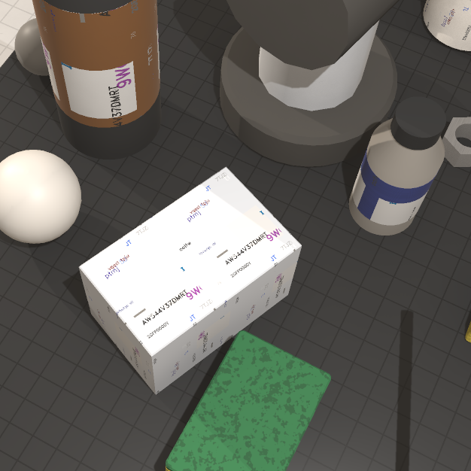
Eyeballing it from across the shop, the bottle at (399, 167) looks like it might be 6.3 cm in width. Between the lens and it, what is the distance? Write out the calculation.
Real span ≈ 4.5 cm
Opposite edges: (367, 149), (432, 181)
Span in the image = √((432 − 367)² + (181 − 149)²) = 72 px
Focal length ≈ 810 px
Depth = focal length × real span ÷ span in the image = 810 × 4.5 ÷ 72 = 50.6 cm
